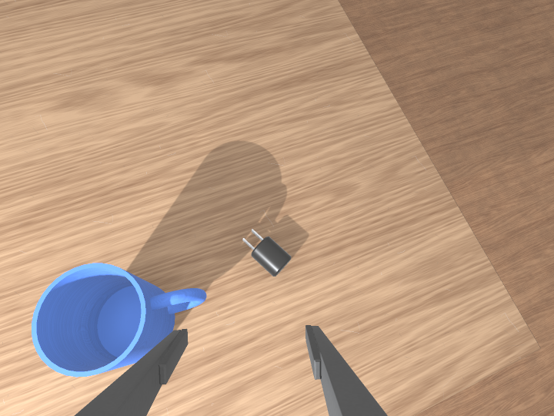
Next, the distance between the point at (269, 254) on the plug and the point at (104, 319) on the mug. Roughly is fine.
Around 16 centimeters.
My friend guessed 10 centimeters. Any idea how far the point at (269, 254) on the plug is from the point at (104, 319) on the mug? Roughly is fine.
Around 16 centimeters.
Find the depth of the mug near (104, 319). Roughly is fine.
Around 33 centimeters.
